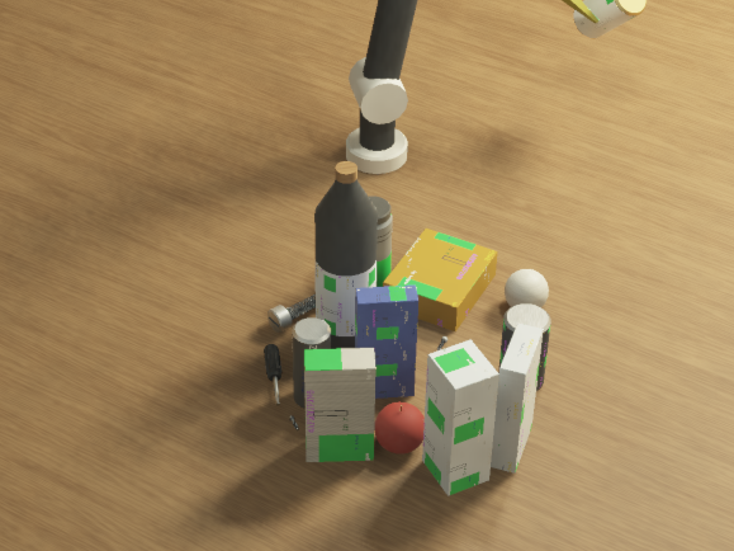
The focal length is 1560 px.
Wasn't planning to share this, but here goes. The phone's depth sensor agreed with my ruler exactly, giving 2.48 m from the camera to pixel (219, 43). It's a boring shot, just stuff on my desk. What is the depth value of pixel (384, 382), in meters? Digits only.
1.86
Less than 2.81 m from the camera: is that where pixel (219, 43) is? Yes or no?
yes
